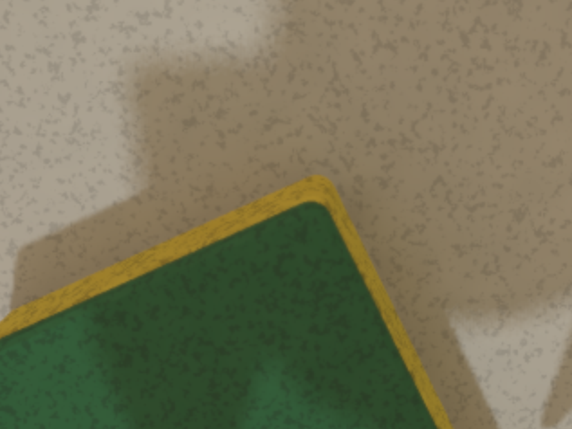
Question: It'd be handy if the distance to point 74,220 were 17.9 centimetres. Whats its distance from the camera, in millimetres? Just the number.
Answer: 169

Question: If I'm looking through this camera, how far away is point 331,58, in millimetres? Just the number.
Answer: 155

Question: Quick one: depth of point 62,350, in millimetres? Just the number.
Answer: 148

